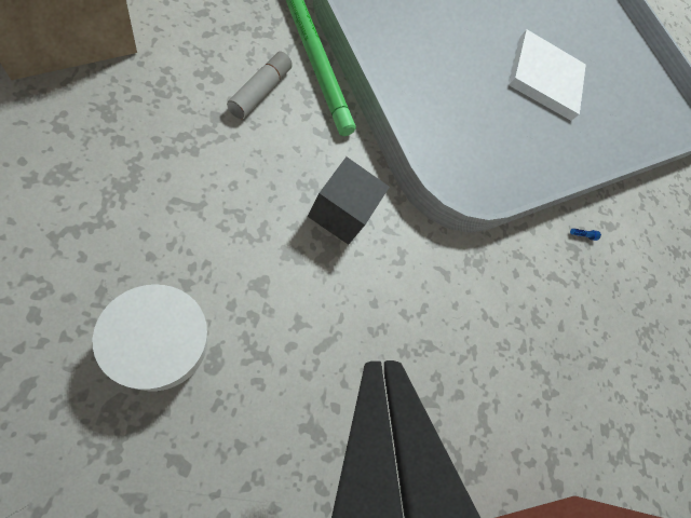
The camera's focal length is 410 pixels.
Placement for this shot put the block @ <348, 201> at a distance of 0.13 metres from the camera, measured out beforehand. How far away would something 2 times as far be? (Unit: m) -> 0.26 metres.
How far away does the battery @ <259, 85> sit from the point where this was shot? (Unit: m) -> Approx. 0.147 metres.
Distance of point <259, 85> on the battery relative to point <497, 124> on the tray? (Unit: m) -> Approx. 0.107 metres.
